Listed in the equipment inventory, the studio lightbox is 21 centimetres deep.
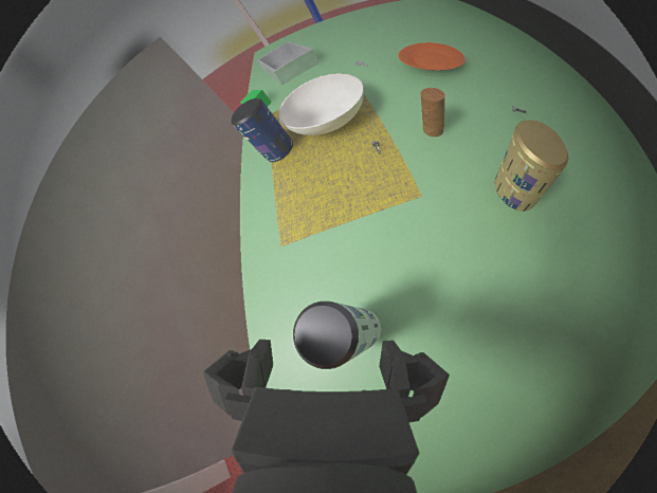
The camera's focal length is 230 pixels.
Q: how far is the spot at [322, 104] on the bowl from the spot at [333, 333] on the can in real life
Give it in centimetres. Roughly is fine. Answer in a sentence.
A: As the crow flies, the spot at [333, 333] on the can to the spot at [322, 104] on the bowl is 46 centimetres.
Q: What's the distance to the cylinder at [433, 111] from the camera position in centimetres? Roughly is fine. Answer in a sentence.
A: The range from the camera to the cylinder at [433, 111] is 27 centimetres.
